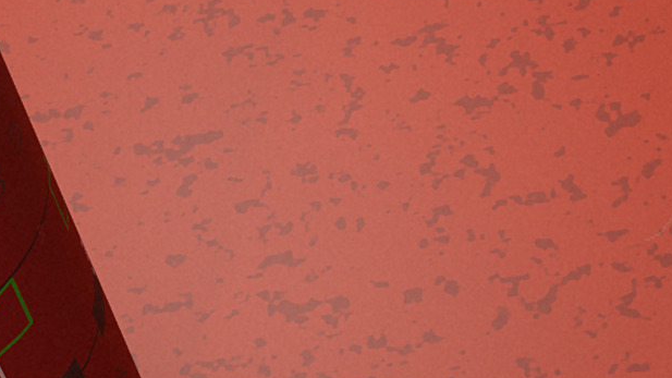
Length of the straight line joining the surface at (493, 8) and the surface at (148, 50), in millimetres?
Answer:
77
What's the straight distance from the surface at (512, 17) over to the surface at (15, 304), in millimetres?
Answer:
164
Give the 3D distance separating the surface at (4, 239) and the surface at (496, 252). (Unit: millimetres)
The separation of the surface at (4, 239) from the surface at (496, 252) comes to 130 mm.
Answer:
130
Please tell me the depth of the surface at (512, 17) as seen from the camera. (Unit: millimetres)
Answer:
597
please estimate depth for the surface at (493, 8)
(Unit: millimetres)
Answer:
600
